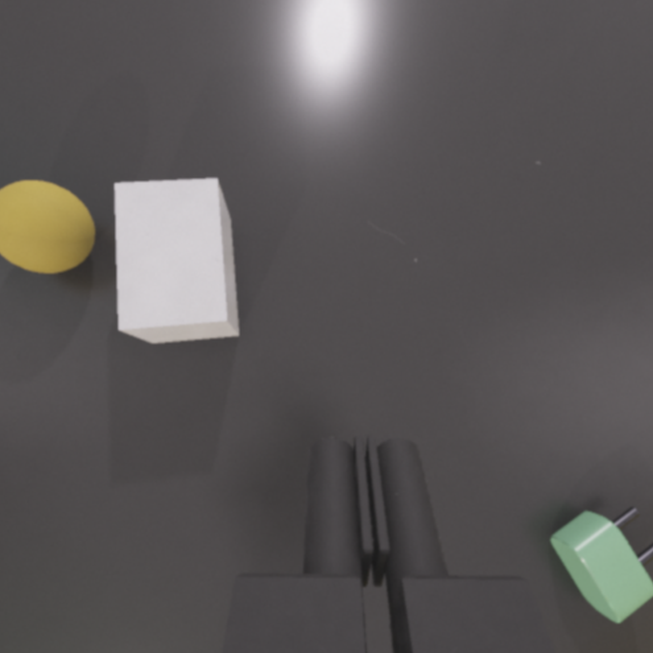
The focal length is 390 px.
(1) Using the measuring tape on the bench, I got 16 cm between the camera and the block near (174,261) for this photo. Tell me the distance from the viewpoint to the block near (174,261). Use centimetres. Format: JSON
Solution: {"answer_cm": 16}
